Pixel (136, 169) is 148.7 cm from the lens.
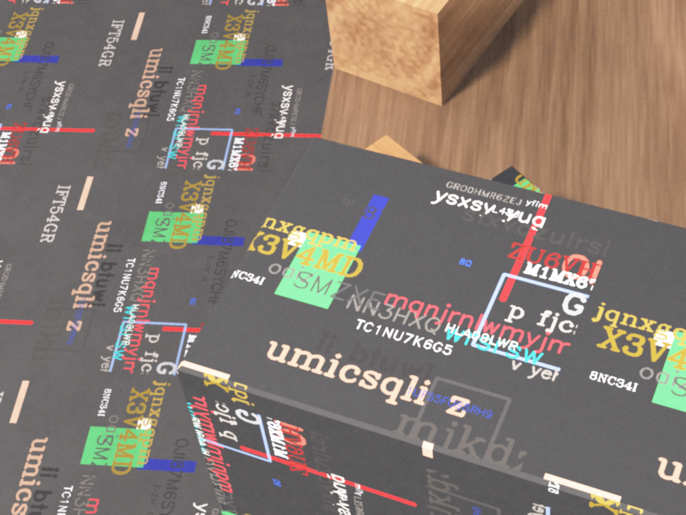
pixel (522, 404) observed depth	21.4 cm
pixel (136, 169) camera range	148.7 cm
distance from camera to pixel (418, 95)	52.1 cm
